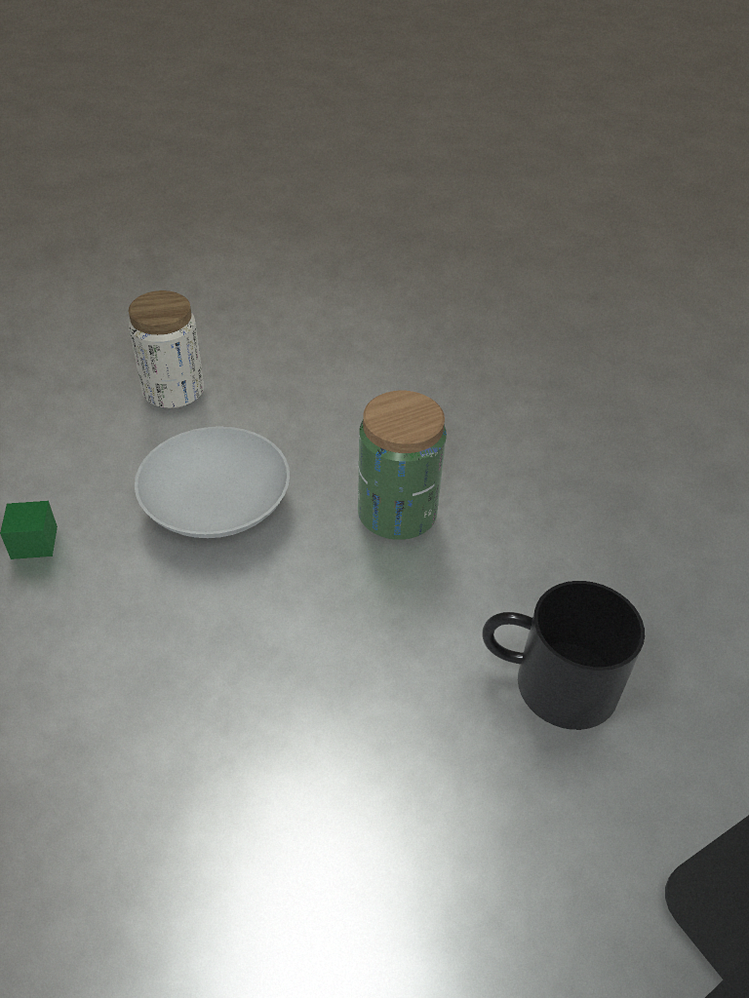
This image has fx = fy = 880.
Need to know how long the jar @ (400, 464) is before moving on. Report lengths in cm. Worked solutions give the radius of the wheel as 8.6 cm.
14.2

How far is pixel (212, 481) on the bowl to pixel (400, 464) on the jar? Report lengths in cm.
22.4

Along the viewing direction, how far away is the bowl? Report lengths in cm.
89.7

